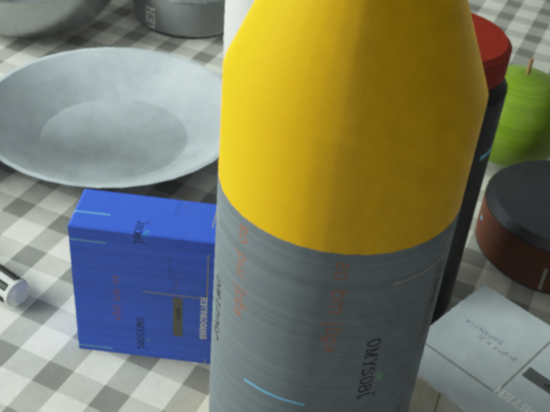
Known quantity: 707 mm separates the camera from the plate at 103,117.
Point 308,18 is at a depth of 274 mm.
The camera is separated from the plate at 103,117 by 707 mm.
